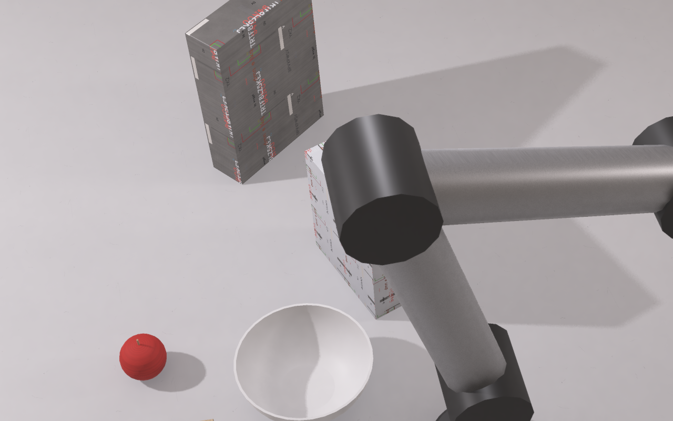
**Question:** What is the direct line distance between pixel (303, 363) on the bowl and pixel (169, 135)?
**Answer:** about 48.9 cm

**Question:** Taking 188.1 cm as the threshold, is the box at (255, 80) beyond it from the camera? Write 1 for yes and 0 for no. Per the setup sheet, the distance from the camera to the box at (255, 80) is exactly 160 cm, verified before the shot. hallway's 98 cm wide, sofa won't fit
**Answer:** 0

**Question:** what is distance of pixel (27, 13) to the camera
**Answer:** about 200.1 cm

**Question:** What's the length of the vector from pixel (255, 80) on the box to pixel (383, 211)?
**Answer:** about 69.2 cm

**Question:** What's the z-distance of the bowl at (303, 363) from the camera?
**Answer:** about 147.3 cm

